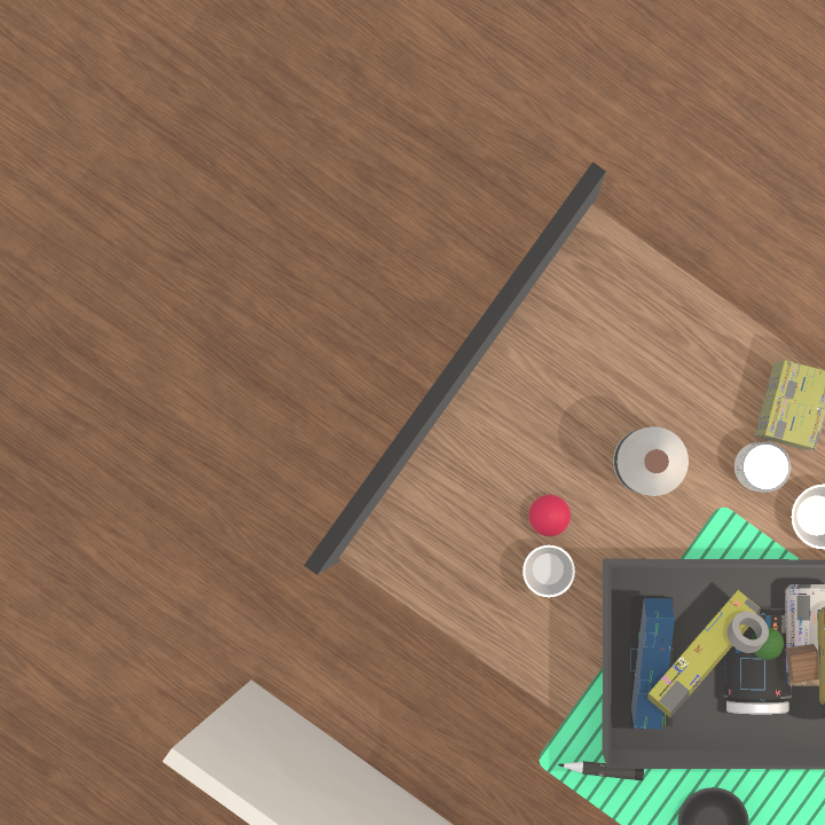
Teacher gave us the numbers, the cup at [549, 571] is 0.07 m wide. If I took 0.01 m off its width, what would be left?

0.06 m

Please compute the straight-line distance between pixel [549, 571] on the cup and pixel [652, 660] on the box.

0.23 m

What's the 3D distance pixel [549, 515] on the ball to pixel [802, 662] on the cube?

0.4 m

